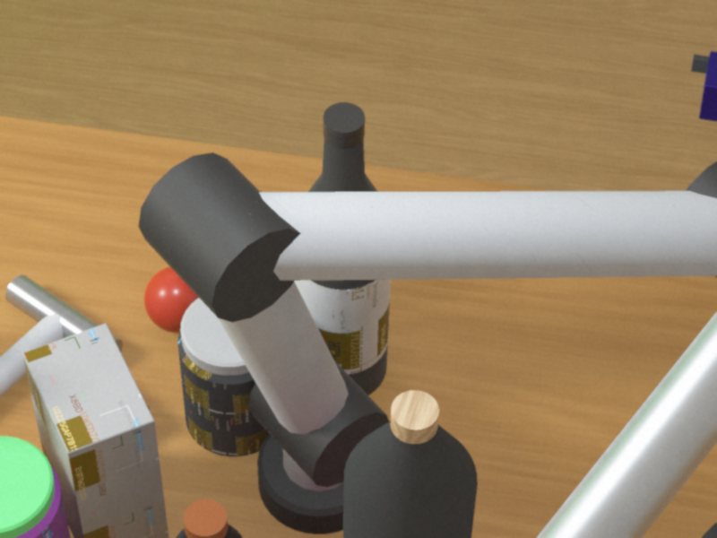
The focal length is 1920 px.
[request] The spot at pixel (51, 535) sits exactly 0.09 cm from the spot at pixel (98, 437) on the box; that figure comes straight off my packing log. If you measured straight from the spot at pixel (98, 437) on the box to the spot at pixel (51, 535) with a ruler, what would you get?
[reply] That 0.09 cm doesn't fit this picture. I'd estimate 0.09m.
